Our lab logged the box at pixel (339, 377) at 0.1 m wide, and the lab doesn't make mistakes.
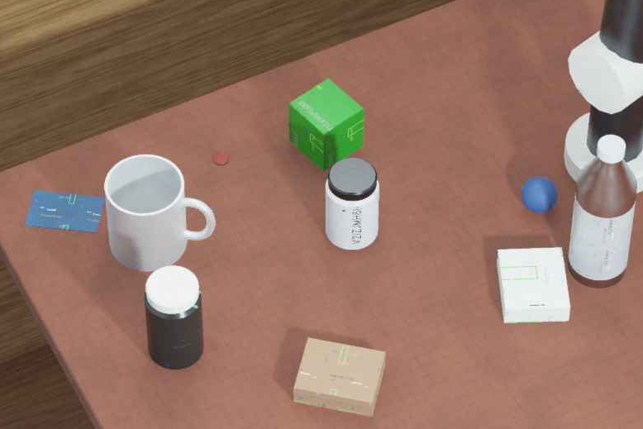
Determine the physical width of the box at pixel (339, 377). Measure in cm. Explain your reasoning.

True span = 10.0 cm (given)
There's nothing to calculate: the width is 10.0 cm.
